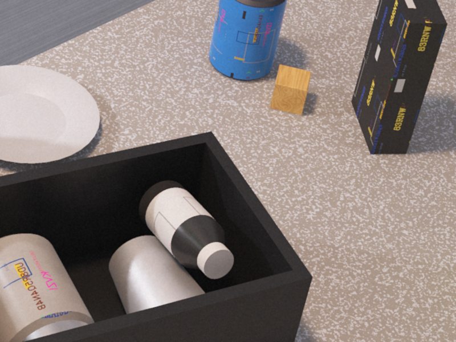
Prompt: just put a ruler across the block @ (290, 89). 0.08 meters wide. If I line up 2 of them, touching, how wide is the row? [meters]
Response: 0.16 meters

